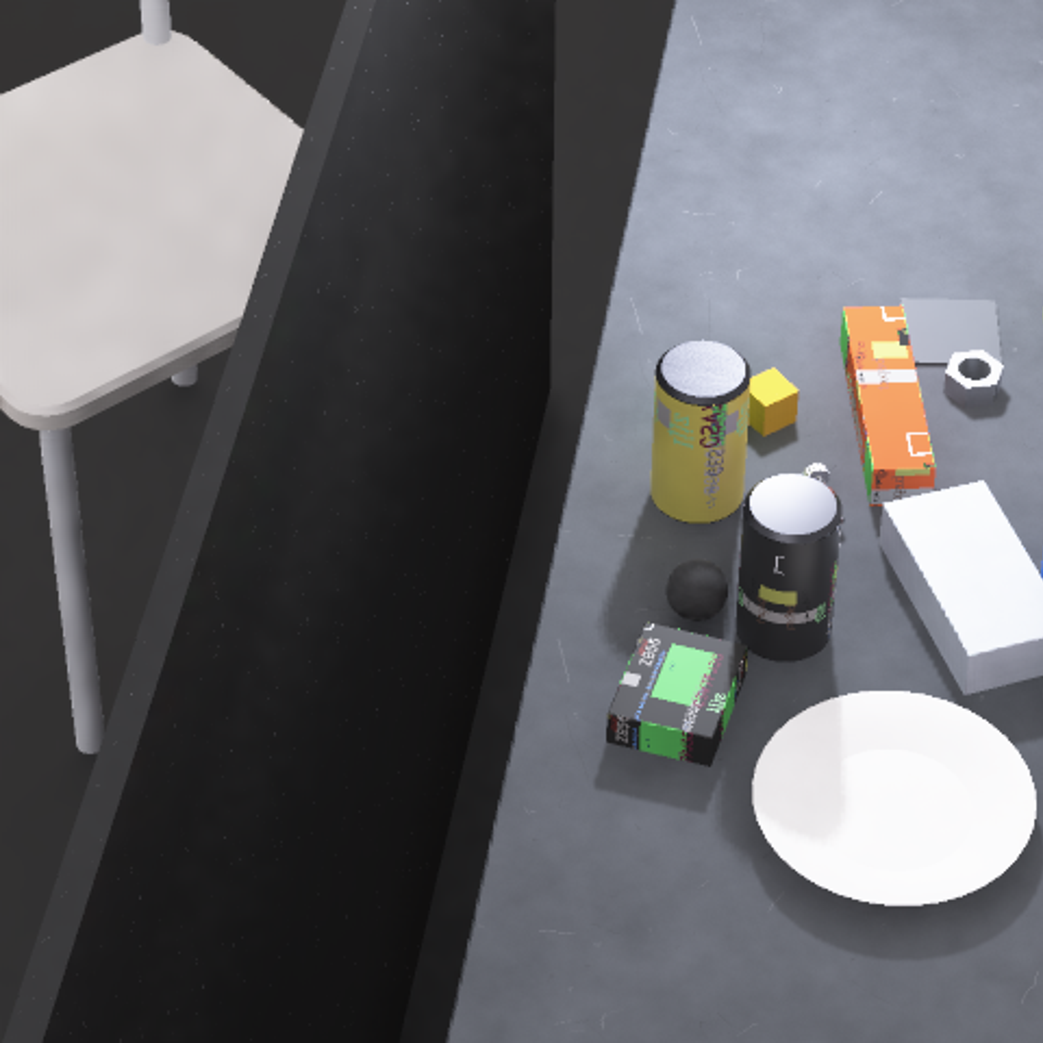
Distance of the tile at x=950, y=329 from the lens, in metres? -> 2.73 m.
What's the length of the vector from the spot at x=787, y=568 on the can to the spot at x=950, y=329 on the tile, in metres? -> 0.39 m.
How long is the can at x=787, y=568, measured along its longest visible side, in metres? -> 0.13 m.
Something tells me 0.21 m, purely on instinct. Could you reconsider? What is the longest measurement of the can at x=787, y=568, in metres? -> 0.13 m.
